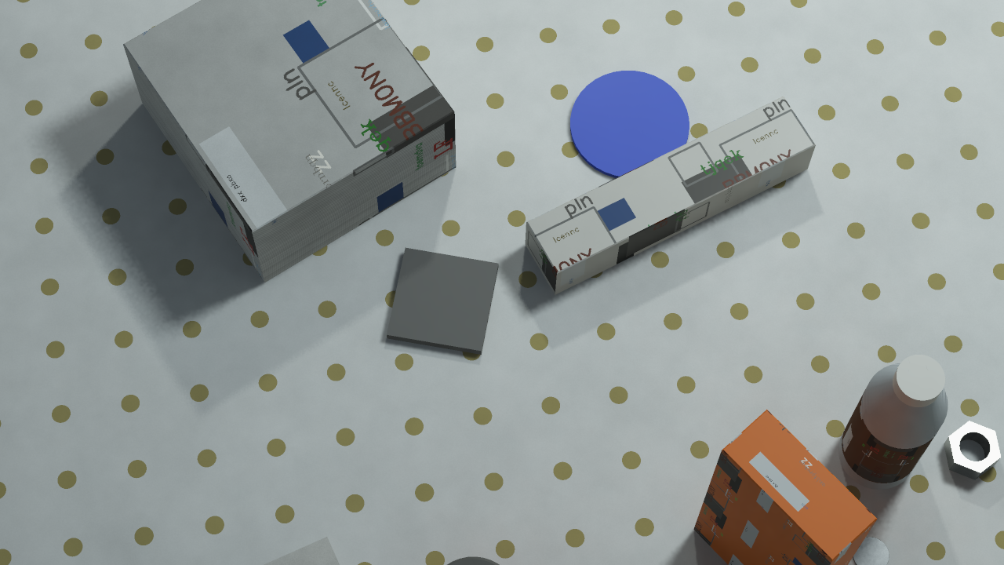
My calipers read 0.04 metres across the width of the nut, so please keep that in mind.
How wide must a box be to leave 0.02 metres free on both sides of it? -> That would be 0.08 metres.
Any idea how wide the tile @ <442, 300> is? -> 0.07 metres wide.
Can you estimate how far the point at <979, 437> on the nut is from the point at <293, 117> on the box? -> I get 0.51 metres.
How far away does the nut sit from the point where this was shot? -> The depth is 1.41 metres.
